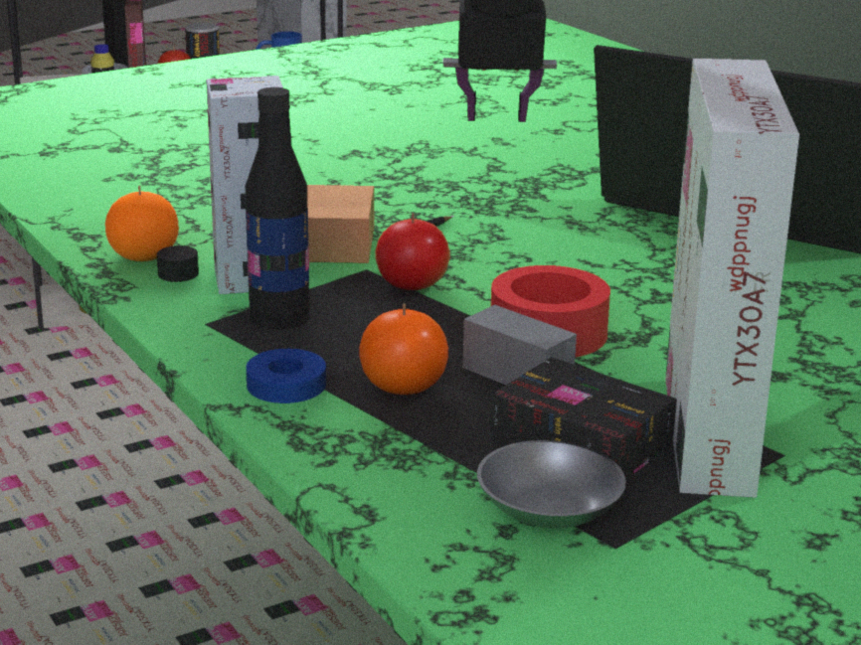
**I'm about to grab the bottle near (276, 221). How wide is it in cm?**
Approximately 6cm.

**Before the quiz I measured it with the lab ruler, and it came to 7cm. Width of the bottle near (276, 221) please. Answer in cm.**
7cm wide.

